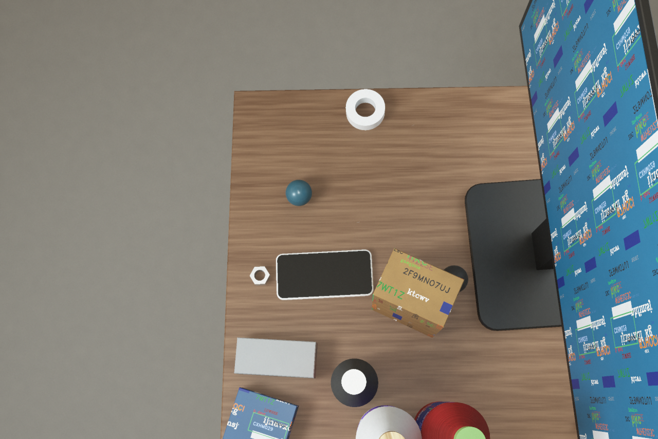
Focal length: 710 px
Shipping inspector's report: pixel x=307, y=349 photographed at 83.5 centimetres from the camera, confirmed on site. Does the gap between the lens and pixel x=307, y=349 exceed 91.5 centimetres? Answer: No.
